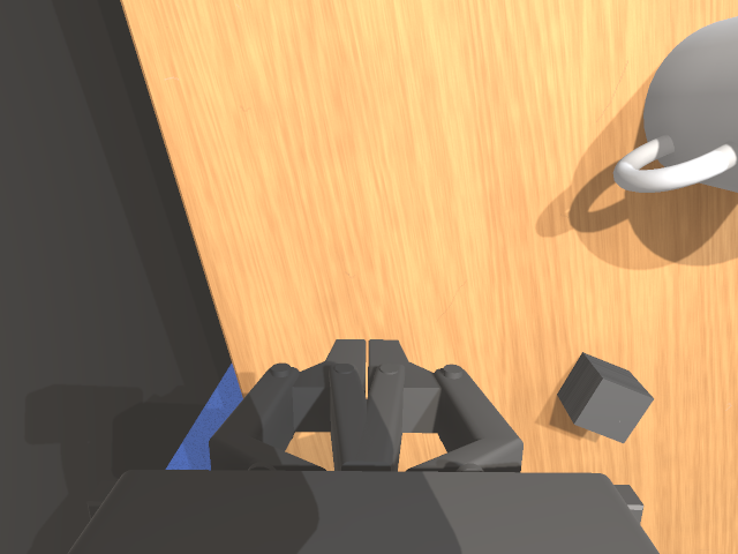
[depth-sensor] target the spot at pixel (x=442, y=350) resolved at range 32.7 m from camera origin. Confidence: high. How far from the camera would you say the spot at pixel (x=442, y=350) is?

It looks closer to 32.7 centimetres, so I'd double-check that 32.7 m.

